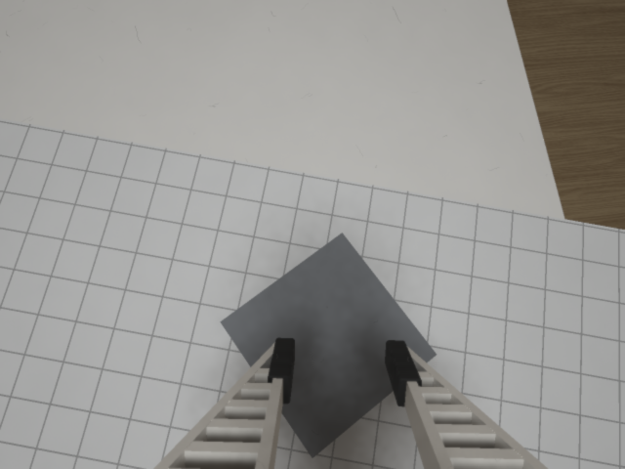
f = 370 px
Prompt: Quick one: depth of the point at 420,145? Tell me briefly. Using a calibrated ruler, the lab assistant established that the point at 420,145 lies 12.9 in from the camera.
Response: From what you told me, 12.9 in.

